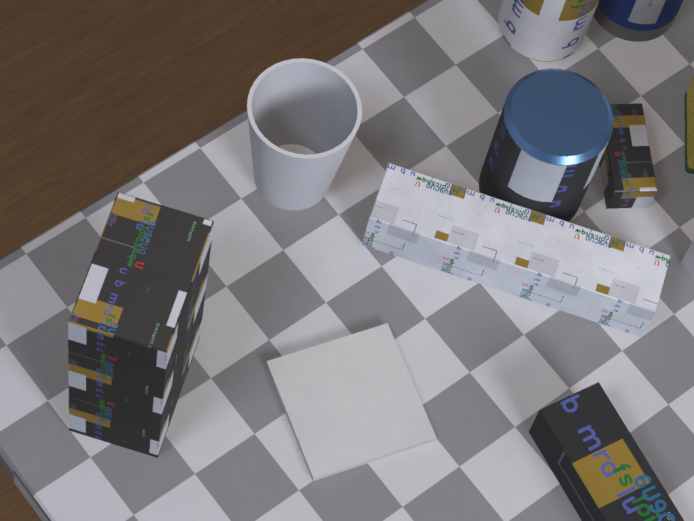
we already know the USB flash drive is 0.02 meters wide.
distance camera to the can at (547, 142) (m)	1.42
